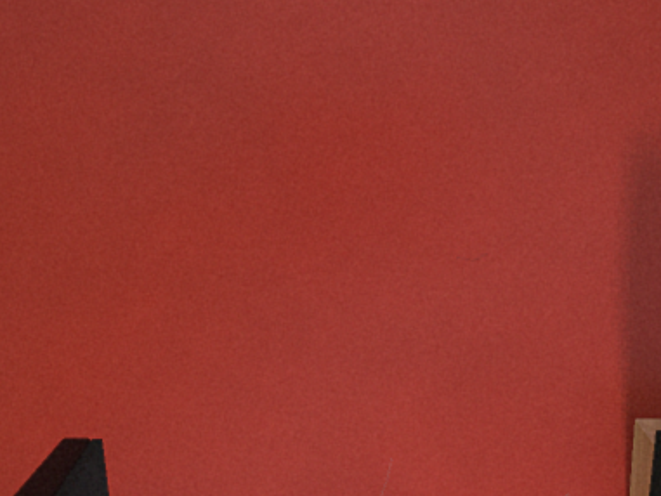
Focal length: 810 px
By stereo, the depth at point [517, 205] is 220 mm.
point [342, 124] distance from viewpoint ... 217 mm
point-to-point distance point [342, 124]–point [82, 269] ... 84 mm
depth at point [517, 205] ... 220 mm
